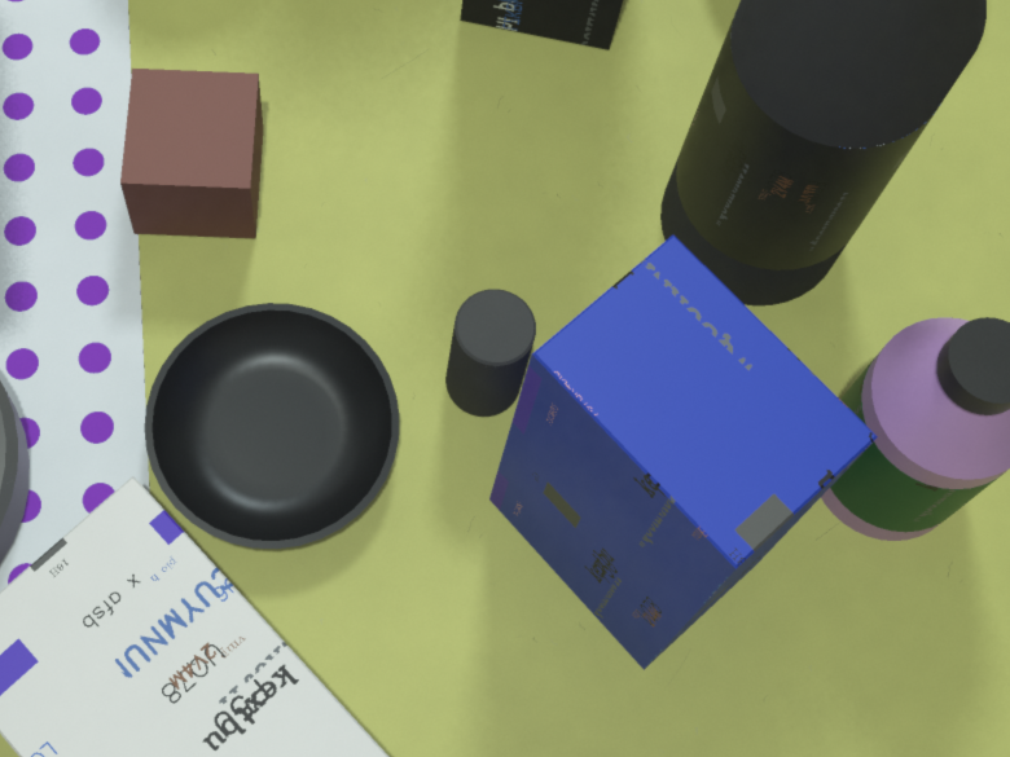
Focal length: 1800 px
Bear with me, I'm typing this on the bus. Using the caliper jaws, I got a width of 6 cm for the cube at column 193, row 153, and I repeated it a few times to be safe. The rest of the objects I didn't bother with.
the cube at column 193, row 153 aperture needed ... 6 cm
